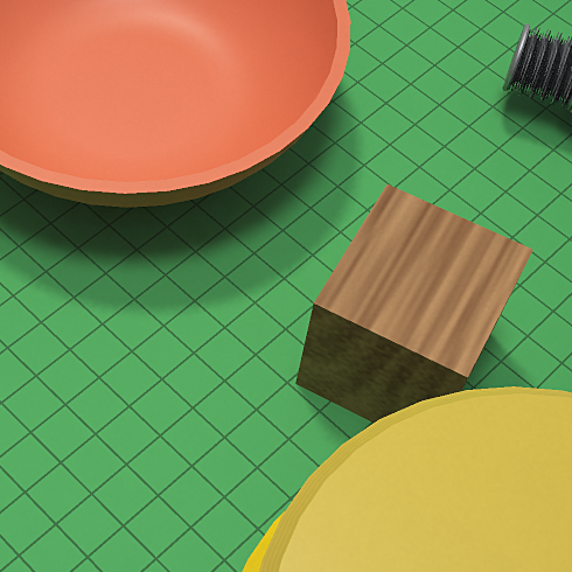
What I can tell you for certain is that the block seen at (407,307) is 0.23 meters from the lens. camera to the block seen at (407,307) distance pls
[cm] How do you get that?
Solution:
Distance from the camera ≈ 23.0 cm (given)
There's nothing to calculate: the depth is 23.0 cm.
